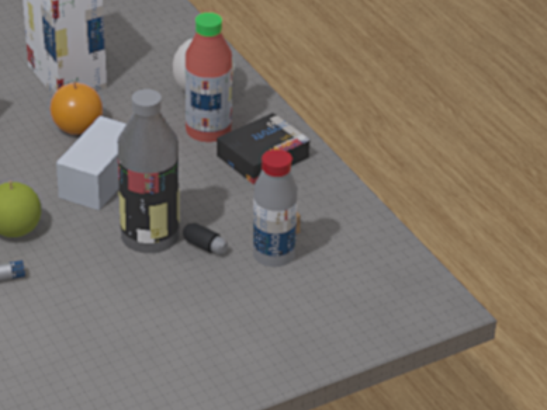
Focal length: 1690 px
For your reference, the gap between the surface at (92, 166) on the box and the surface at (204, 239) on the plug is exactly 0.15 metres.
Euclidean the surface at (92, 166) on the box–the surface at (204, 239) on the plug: 0.15 metres.
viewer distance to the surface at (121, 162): 1.7 metres.
